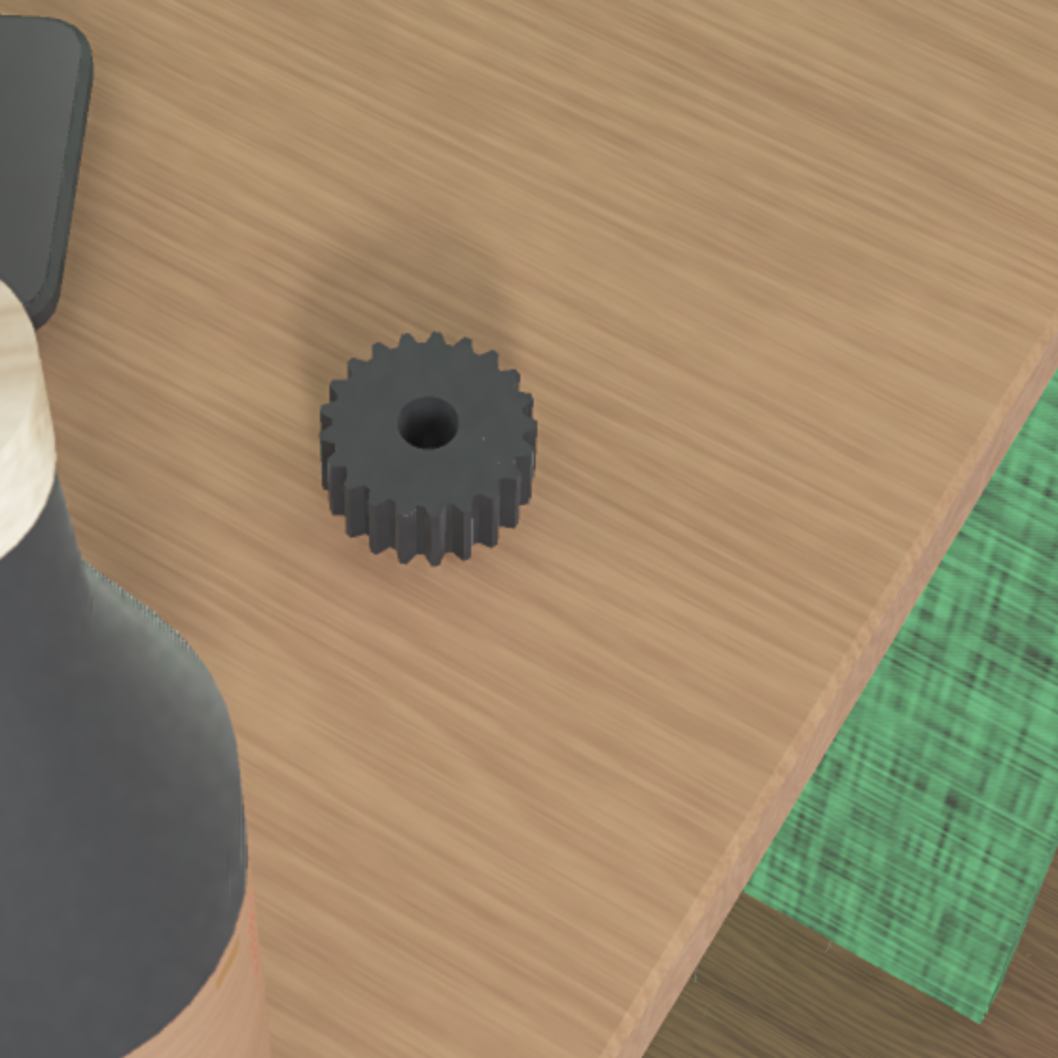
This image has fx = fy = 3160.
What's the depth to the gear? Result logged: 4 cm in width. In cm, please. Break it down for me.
Actual size = 4.0 cm (from the question)
Edges: (320, 448), (534, 448)
Size in pixels = 534 - 320 = 214 px
Distance from the camera = focal length · actual size / size in pixels = 3160 · 4.0 / 214 = 59.1 cm
